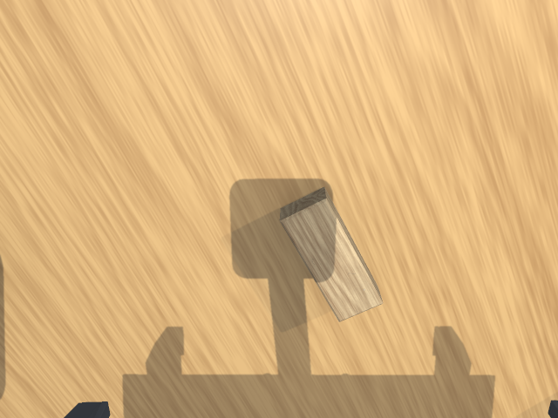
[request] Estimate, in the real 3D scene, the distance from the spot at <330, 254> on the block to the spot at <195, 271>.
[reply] 6.2 centimeters.
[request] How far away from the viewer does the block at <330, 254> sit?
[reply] 18.4 centimeters.
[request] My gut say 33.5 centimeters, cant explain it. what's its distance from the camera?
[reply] 18.4 centimeters.
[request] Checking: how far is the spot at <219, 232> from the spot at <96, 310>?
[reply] 7.1 centimeters.
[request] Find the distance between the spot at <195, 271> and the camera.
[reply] 20.6 centimeters.
